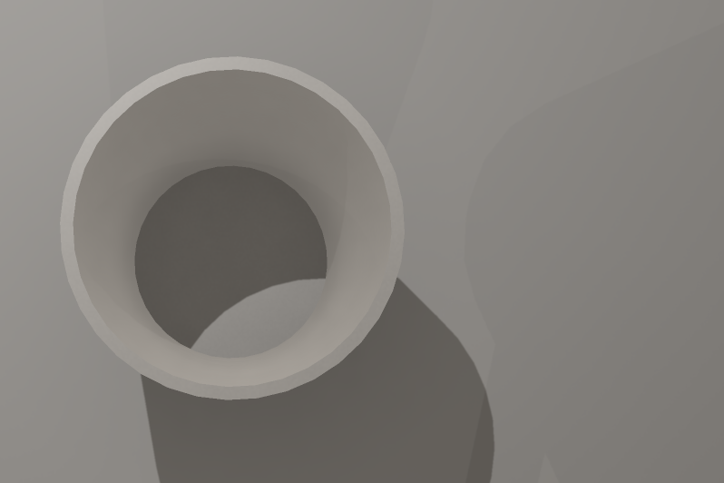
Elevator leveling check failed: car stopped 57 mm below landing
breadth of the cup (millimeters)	78
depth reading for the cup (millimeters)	931
